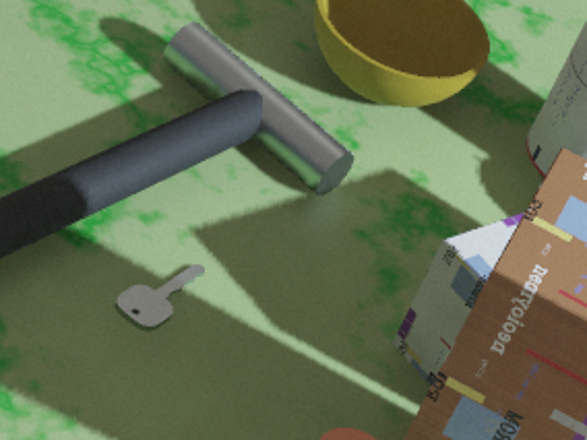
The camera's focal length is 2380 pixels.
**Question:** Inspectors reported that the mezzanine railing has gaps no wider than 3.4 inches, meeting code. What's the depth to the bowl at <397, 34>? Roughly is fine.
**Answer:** approximately 51 inches

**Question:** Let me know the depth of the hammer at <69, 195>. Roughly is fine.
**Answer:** approximately 43 inches

